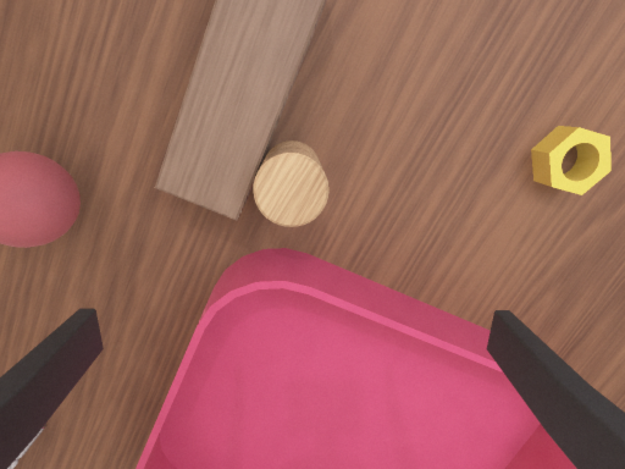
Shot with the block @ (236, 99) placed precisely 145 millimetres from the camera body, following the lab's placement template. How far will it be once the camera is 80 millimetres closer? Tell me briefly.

That comes to 65 millimetres.

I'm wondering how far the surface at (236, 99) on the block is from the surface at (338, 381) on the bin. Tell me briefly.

Straight line: 165 millimetres.

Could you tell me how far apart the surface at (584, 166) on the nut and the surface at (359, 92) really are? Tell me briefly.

I get 114 millimetres.

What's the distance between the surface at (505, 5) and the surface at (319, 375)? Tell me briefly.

It comes to 206 millimetres.

